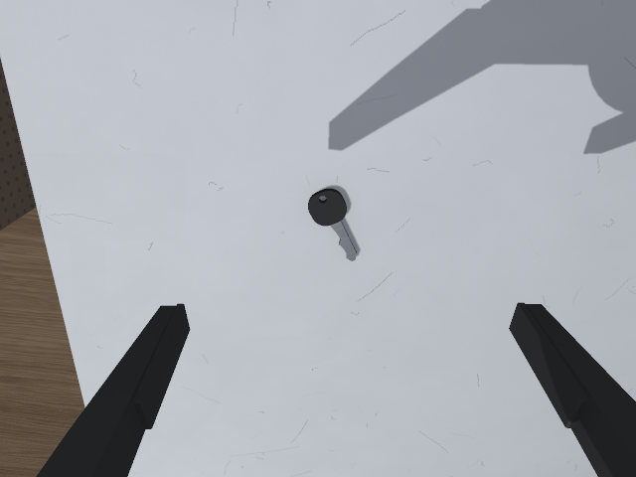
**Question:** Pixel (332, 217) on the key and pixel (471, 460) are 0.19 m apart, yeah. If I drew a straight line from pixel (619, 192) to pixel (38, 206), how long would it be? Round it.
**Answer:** 0.24 m

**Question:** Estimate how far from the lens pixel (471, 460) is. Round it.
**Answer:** The depth is 0.25 m.

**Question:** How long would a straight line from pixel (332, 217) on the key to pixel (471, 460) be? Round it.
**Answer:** It comes to 0.19 m.

